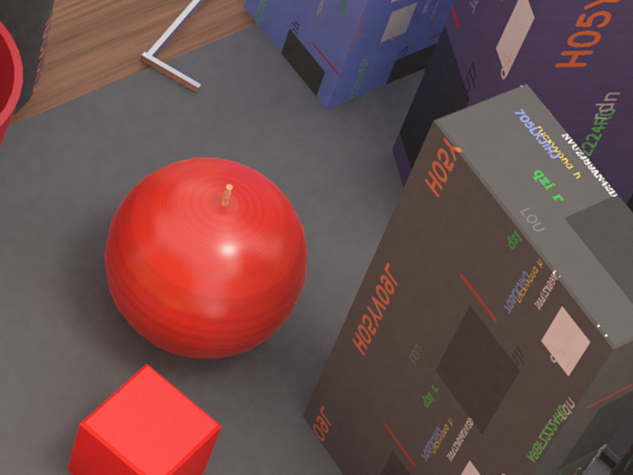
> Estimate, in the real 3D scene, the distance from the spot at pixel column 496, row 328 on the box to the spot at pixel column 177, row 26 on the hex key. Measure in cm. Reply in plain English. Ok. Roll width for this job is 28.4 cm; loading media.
Roughly 29 cm in a straight line.
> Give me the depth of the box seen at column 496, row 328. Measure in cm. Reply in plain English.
About 62.5 cm from the camera.
